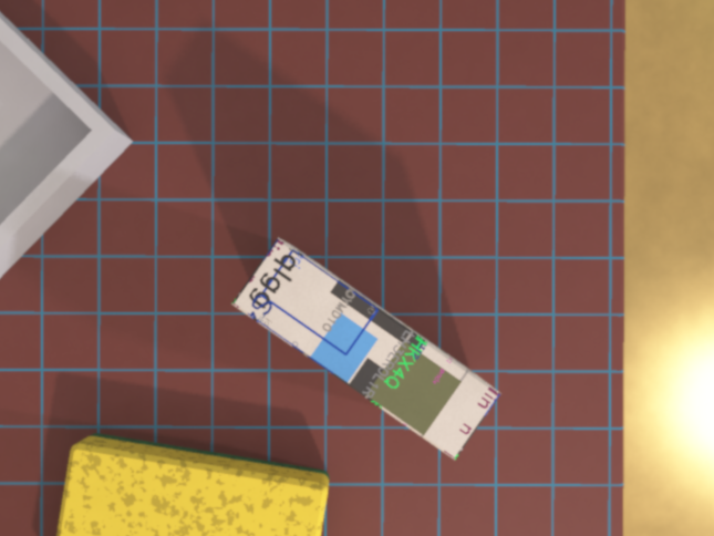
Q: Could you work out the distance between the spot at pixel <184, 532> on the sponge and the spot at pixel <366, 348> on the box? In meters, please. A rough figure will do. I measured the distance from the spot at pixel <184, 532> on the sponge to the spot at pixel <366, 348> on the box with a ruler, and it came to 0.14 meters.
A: 0.14 meters
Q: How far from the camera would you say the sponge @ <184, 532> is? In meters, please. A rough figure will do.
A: roughly 0.39 meters
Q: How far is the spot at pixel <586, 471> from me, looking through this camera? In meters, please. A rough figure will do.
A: roughly 0.42 meters
